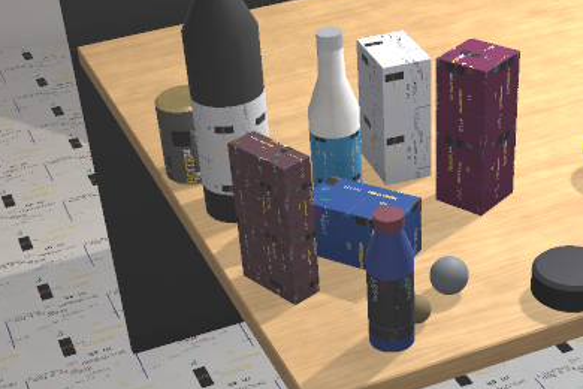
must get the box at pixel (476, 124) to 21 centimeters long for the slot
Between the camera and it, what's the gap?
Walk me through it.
Real size: about 19.9 cm
Opposite edges: (470, 211), (479, 41)
Size in pixels = sqrt((479 - 470)^2 + (211 - 41)^2) = 170 px
Focal length: about 1120 px
Depth = focal length * real size / size in pixels = 1120 * 19.9 / 170 = 131.1 cm
